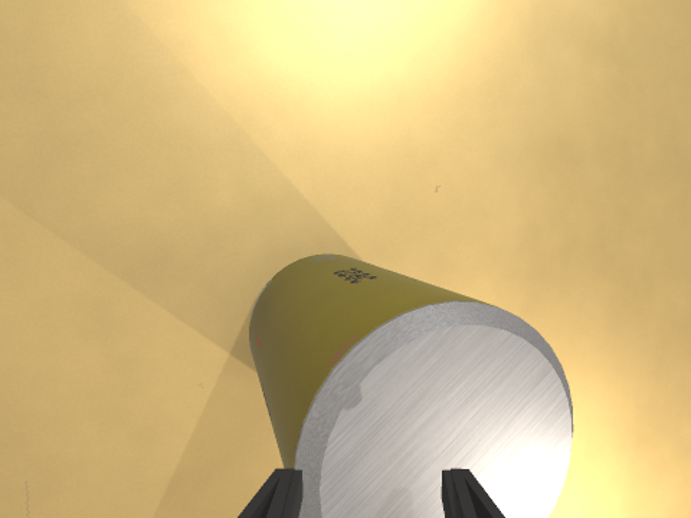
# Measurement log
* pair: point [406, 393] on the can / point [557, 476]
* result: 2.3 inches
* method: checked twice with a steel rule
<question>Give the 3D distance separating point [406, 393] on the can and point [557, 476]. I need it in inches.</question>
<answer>2.3 inches.</answer>
